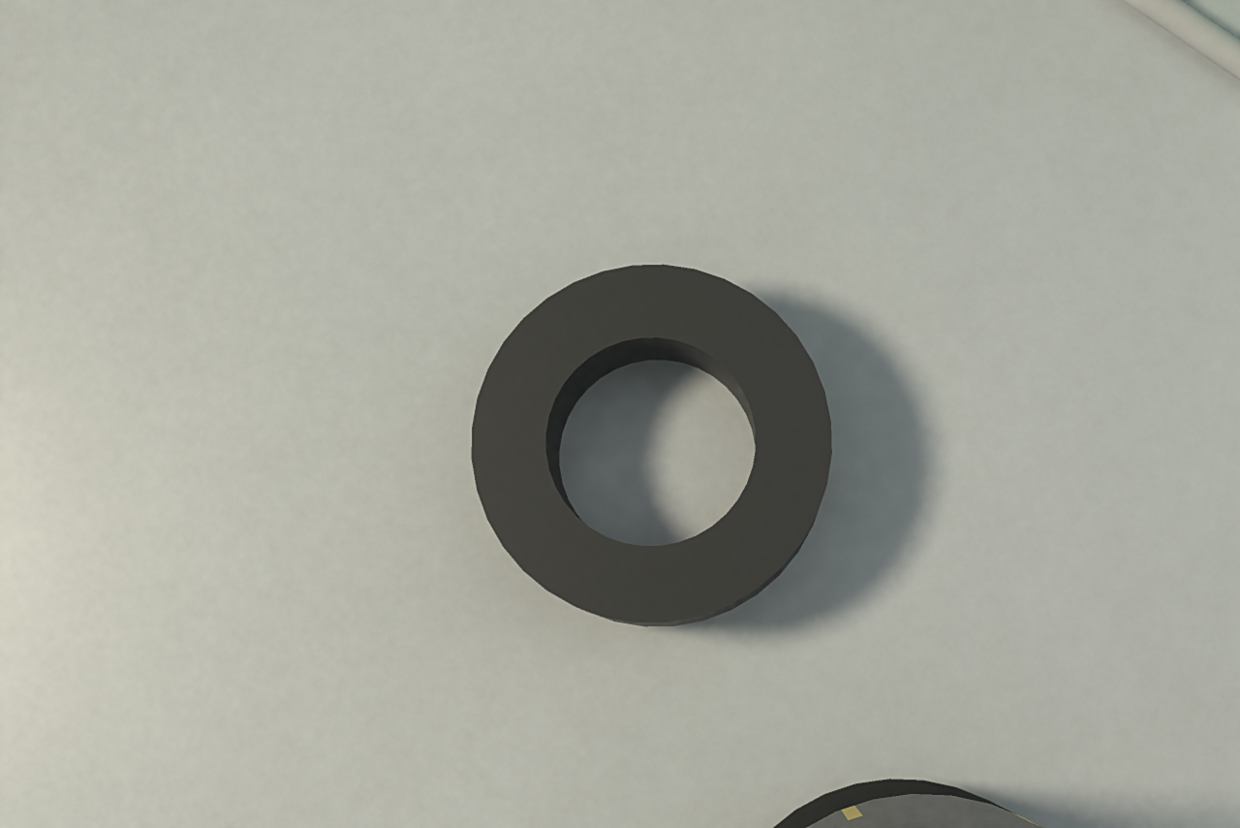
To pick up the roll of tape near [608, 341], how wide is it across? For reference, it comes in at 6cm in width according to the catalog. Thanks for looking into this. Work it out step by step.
Real span ≈ 6.0 cm (your figure)
There's nothing to calculate: the width is 6.0 cm.
